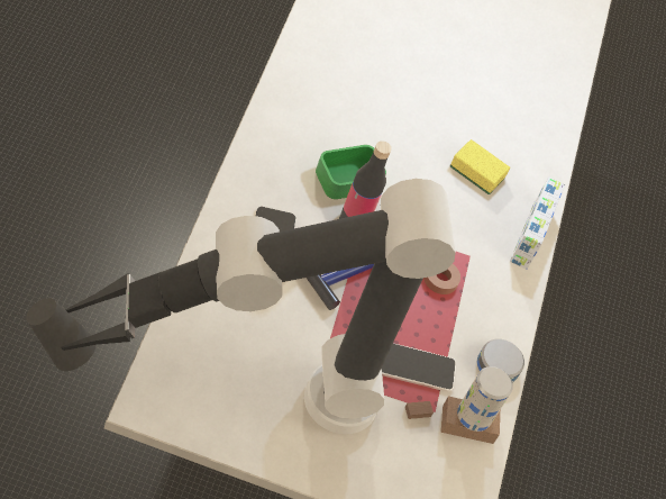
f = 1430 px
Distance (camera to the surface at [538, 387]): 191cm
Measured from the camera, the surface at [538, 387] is 191cm away.
